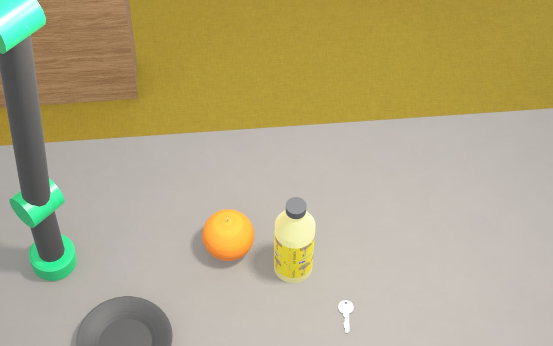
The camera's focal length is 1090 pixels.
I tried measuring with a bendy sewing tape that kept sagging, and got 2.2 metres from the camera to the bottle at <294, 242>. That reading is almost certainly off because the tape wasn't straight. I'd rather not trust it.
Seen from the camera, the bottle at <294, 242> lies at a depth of 1.59 metres.
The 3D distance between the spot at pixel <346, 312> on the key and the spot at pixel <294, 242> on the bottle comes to 0.15 metres.
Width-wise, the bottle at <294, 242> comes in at 0.06 metres.
